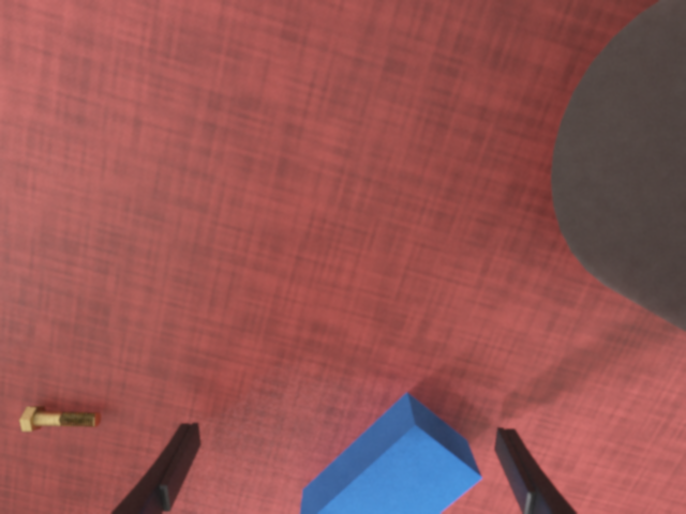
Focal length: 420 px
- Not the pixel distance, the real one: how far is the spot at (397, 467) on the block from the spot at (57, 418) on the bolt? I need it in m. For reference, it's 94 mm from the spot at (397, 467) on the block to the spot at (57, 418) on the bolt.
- 0.094 m
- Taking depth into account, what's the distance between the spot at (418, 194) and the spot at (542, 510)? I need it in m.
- around 0.075 m
